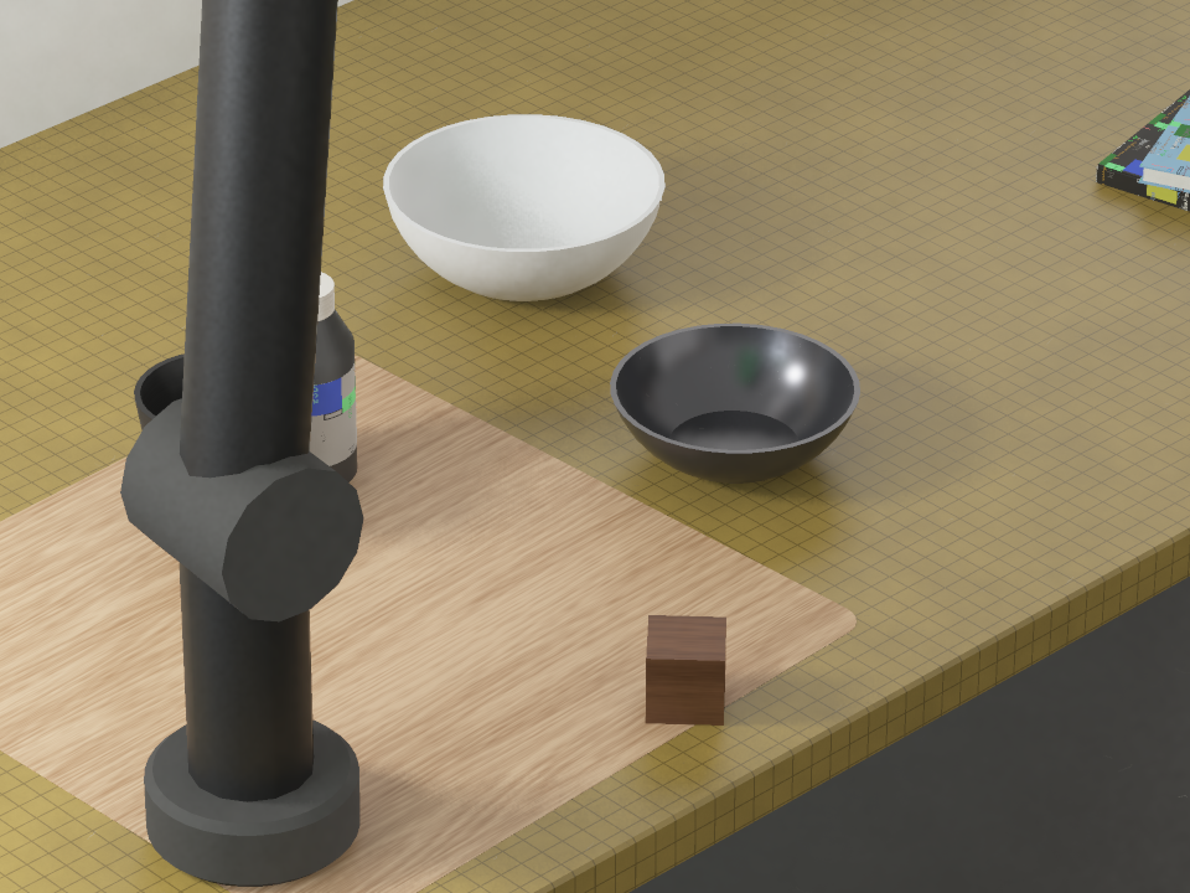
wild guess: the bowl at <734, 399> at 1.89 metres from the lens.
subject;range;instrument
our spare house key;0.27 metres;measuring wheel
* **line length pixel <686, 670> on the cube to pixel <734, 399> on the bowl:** 0.28 metres
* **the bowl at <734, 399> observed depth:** 2.73 metres
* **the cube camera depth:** 2.49 metres
